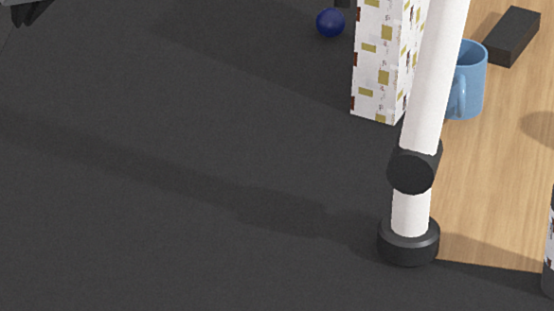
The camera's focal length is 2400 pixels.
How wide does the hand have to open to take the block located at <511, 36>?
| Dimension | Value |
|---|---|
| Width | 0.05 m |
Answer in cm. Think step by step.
True span = 5.0 cm (given)
Answer: 5.0 cm
